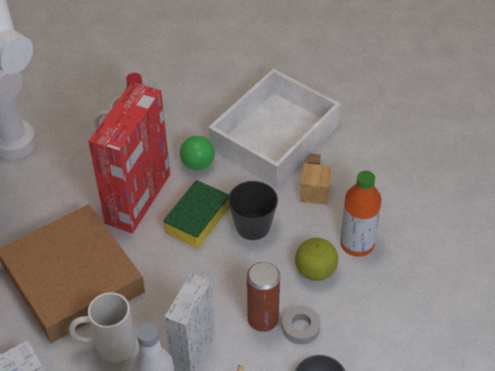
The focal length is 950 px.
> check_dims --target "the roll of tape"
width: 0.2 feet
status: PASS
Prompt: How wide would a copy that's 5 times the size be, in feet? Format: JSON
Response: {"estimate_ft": 1}

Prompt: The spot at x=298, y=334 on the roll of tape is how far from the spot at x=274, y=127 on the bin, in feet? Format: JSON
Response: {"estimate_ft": 1.6}

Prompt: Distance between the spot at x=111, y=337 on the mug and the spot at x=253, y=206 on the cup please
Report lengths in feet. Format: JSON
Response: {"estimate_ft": 1.3}

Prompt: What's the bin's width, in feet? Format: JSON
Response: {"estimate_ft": 0.7}

